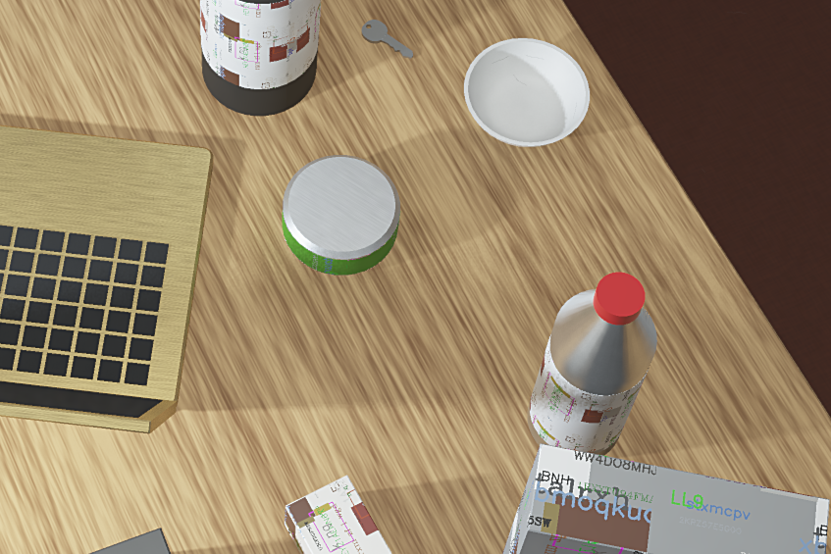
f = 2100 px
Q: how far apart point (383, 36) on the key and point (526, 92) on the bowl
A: 0.12 m
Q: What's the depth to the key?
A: 1.62 m
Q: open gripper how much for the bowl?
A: 0.09 m
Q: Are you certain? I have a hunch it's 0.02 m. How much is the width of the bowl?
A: 0.09 m
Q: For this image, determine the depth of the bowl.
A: 1.59 m
